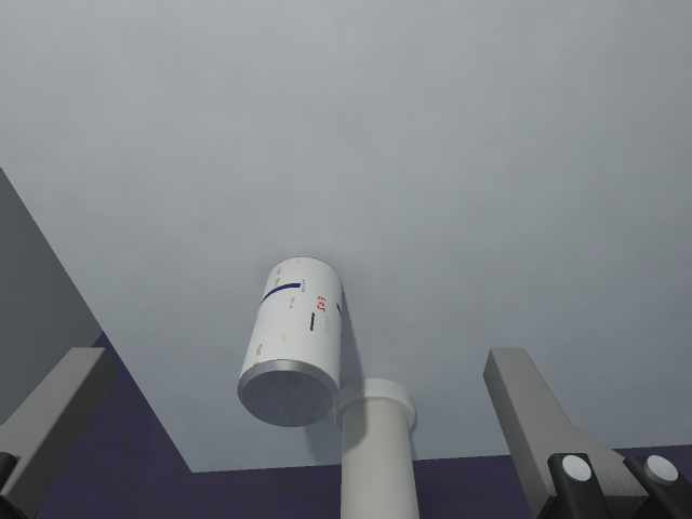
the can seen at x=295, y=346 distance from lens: 25.1 centimeters
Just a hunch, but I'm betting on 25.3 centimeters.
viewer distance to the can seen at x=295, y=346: 25.1 centimeters
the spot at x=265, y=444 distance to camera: 49.9 centimeters
